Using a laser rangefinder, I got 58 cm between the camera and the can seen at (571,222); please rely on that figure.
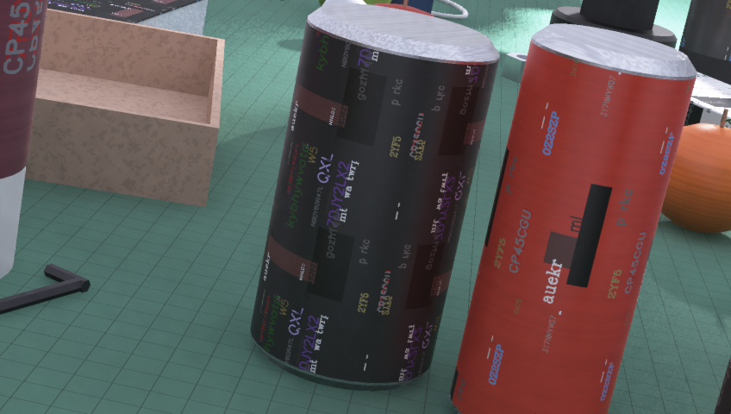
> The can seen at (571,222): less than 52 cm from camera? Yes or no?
no
